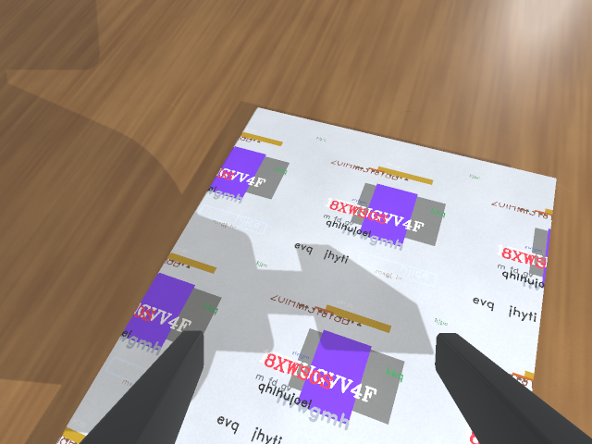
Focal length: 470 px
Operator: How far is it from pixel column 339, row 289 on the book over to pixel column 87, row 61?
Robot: 23.8 centimeters
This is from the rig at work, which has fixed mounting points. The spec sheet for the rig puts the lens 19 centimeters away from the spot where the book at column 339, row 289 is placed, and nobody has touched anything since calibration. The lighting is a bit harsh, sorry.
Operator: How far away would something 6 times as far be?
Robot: 114 centimeters
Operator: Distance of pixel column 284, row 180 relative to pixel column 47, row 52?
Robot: 21.5 centimeters
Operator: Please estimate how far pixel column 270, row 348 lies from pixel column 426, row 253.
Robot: 7.5 centimeters
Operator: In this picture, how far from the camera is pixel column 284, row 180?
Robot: 22.2 centimeters
